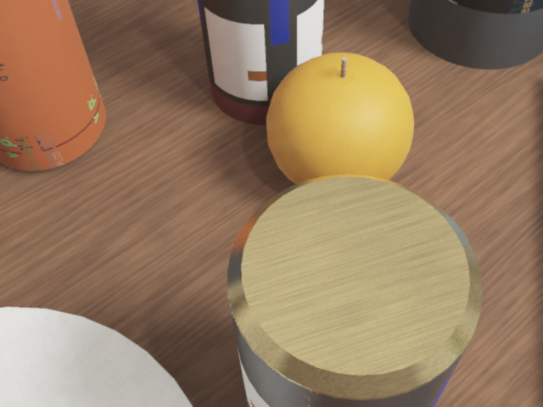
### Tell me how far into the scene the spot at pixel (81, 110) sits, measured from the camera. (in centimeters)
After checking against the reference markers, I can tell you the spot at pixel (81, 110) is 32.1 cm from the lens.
32.1 cm

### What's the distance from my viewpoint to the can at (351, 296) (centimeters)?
15.7 cm

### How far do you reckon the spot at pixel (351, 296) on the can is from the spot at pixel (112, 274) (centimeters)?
17.1 cm

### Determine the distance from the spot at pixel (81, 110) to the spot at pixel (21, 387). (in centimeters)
13.5 cm

